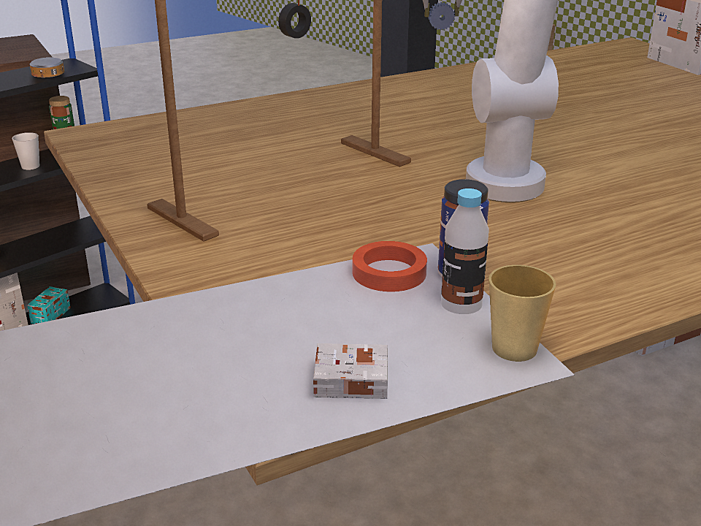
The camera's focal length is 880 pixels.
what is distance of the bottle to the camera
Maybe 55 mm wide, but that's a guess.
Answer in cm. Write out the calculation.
Physical size ~ 5.5 cm
Edge pixels: (444, 249), (486, 253)
Size in the image = sqrt((486 - 444)**2 + (253 - 249)**2) = 42 px
Distance = focal length * physical size / size in the image = 880 * 5.5 / 42 = 115.2 cm
